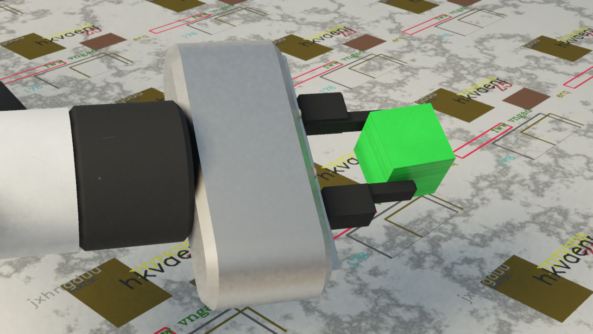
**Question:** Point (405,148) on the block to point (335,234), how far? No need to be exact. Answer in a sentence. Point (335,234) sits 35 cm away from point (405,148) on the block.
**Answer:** Point (405,148) on the block and point (335,234) are 35 cm apart.

